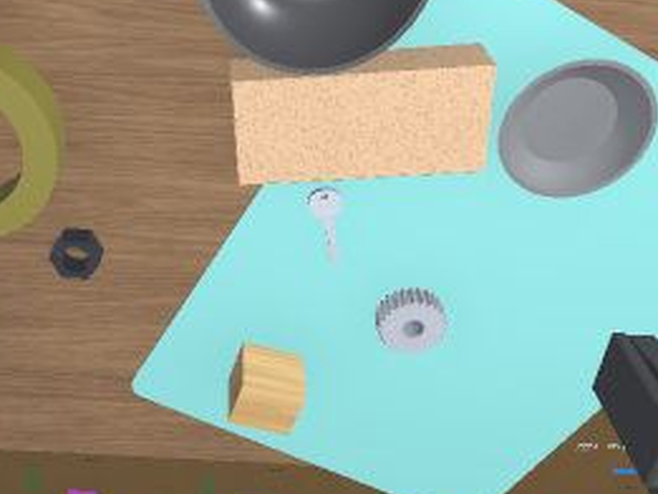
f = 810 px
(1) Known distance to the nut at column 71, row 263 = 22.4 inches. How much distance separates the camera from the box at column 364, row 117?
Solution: about 19.4 inches
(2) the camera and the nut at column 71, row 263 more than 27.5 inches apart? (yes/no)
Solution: no
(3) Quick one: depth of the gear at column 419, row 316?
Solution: about 24.1 inches
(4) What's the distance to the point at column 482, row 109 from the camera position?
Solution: about 19.6 inches
